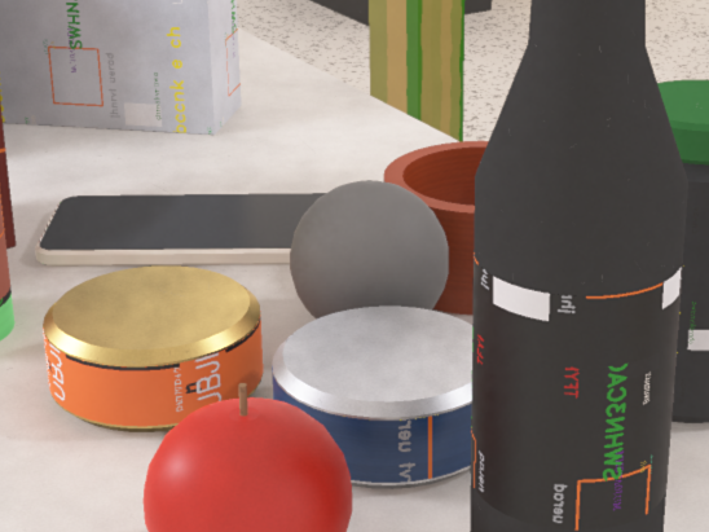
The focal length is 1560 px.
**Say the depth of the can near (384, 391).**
21.5 inches

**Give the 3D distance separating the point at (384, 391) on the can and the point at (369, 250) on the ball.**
3.6 inches

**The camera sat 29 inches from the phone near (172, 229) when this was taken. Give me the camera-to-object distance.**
29 inches

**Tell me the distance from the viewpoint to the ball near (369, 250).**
23.9 inches

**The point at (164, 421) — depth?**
22.6 inches

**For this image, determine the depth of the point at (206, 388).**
22.6 inches

